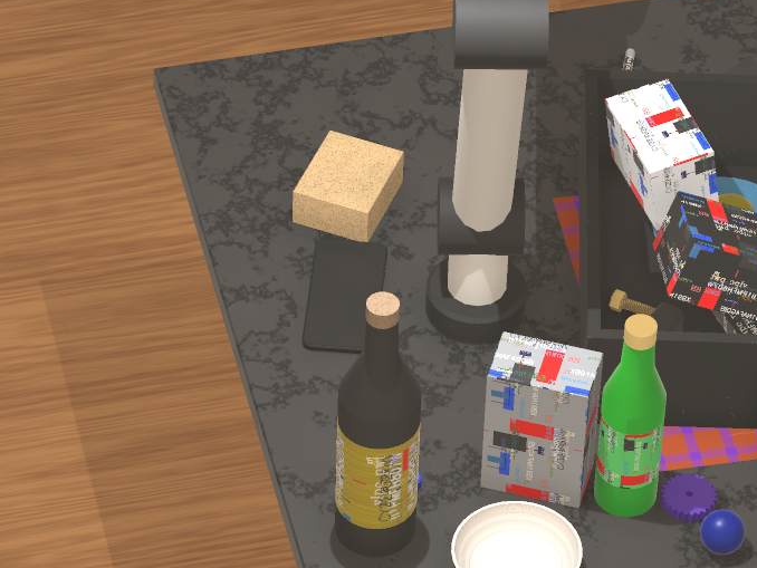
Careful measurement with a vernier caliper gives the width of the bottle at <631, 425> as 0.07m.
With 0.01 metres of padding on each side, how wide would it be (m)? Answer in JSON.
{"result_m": 0.09}

